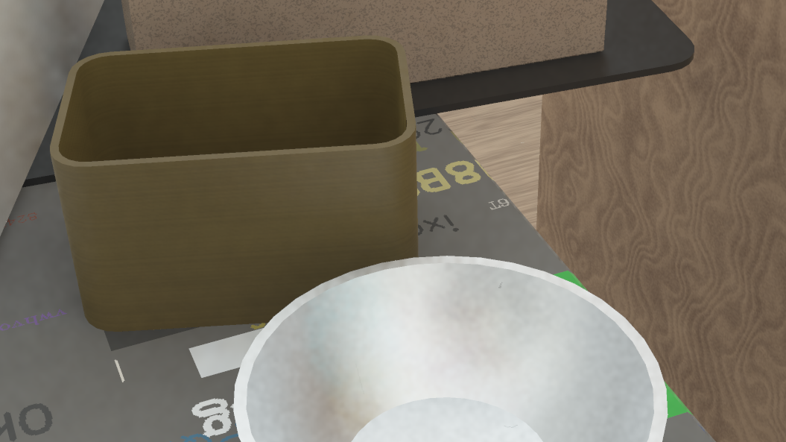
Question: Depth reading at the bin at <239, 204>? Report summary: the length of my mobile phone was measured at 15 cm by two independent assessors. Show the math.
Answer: True size: about 9.7 cm
Edge pixels: (58, 195), (416, 172)
Size in pixels = sqrt((416 - 58)^2 + (195 - 172)^2) = 359 px
Focal length: about 1350 px
Distance from the camera = focal length * true size / size in pixels = 1350 * 9.7 / 359 = 36.5 cm
